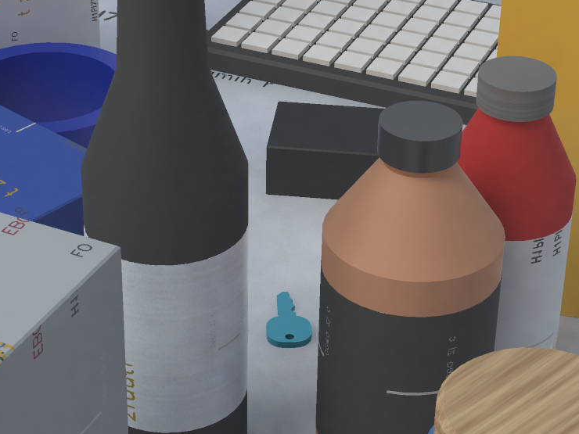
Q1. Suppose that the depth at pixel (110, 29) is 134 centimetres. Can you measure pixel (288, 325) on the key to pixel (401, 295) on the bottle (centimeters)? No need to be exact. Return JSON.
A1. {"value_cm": 21}

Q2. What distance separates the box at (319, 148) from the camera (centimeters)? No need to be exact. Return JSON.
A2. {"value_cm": 111}

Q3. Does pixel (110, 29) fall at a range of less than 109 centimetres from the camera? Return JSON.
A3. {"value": false}

